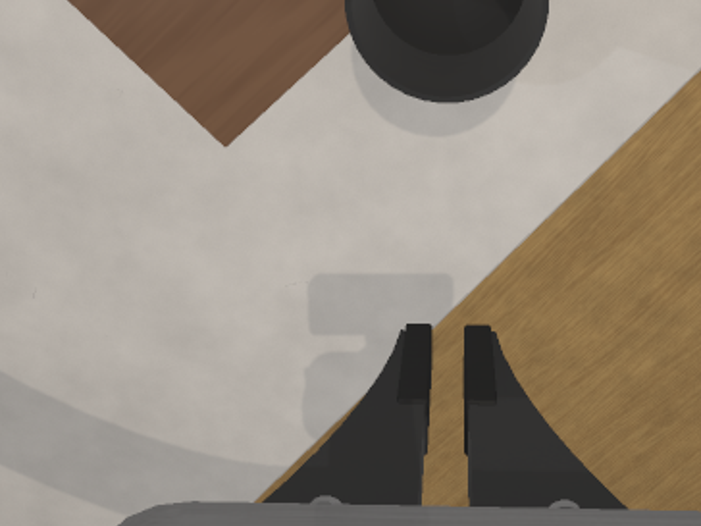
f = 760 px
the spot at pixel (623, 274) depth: 143 cm
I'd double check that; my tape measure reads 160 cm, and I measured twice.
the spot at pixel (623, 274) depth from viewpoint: 160 cm
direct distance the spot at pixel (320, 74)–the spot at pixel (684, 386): 153 cm
